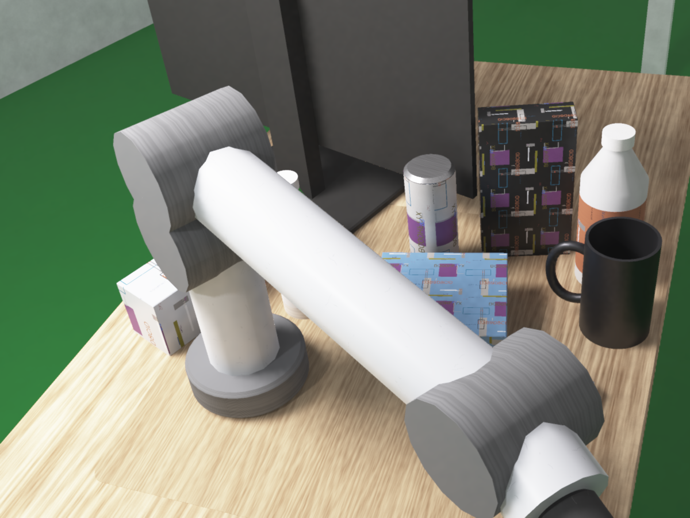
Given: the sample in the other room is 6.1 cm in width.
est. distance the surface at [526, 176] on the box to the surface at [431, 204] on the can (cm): 11
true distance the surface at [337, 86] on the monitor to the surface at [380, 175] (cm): 17
